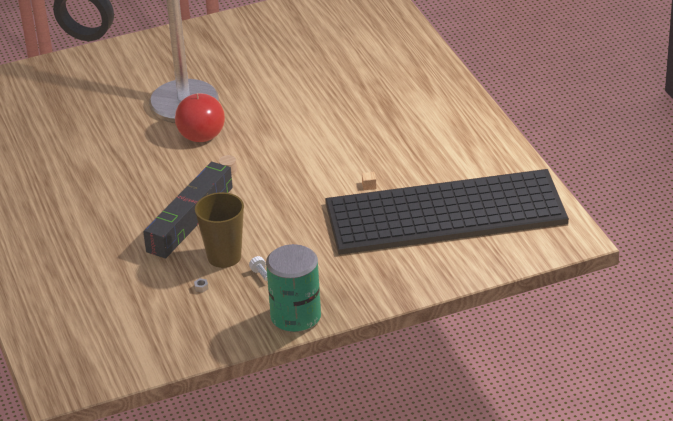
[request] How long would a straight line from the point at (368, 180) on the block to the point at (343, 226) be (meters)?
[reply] Looks like 0.12 m.
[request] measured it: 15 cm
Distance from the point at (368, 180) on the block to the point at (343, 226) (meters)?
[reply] The answer is 0.15 m.
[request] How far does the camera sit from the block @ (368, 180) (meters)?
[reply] That's 3.78 m.
